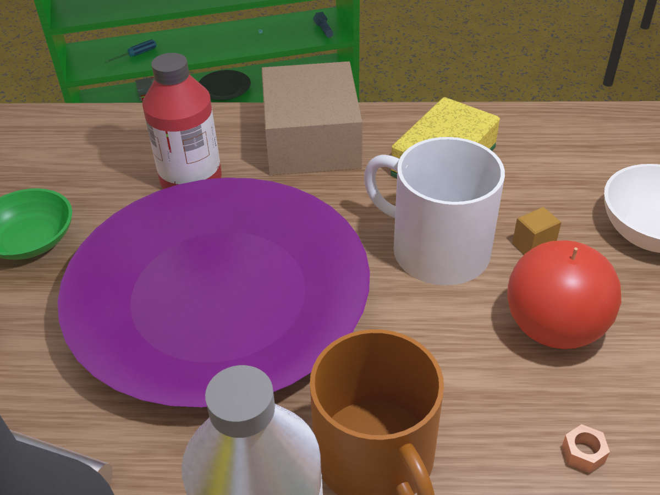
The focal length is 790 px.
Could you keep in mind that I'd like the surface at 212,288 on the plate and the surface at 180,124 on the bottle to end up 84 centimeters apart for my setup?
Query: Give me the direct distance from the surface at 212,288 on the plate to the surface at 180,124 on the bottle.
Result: 14.7 centimeters.
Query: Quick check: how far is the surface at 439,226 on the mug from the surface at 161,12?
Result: 140.2 centimeters.
